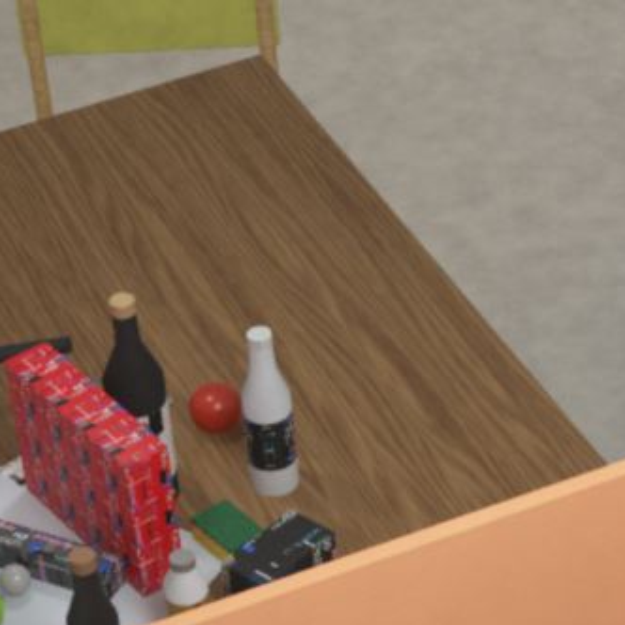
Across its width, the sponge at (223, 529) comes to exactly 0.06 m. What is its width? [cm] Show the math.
Physical span ≈ 6.0 cm (your figure)
Answer: 6.0 cm
